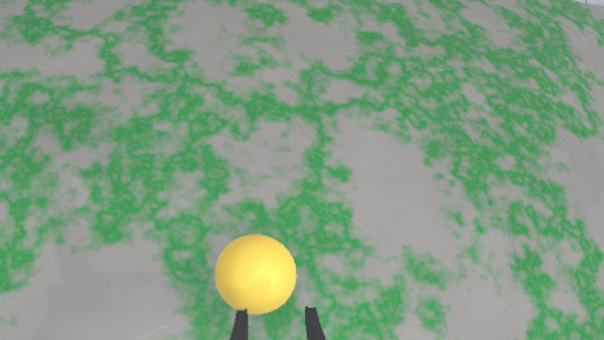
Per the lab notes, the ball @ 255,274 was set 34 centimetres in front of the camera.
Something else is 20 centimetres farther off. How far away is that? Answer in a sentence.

Going by the figure you gave, it's 54 centimetres.

